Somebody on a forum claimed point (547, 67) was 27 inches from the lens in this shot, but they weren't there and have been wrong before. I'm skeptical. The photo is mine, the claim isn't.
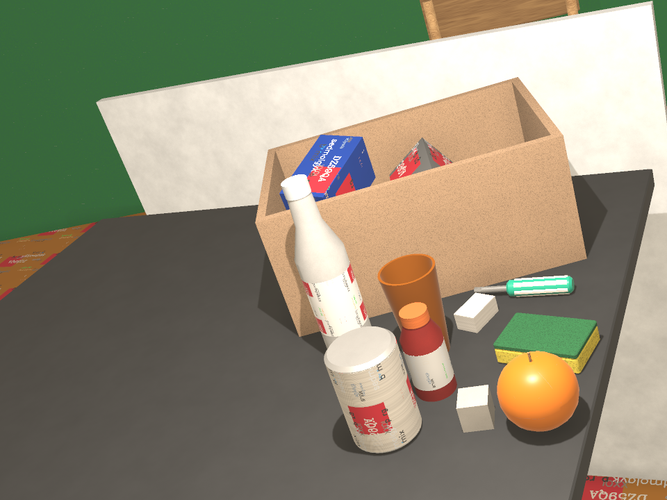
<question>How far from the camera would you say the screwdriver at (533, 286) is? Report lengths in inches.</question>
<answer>39.5 inches</answer>
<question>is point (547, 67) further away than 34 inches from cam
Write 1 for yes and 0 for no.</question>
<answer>1</answer>
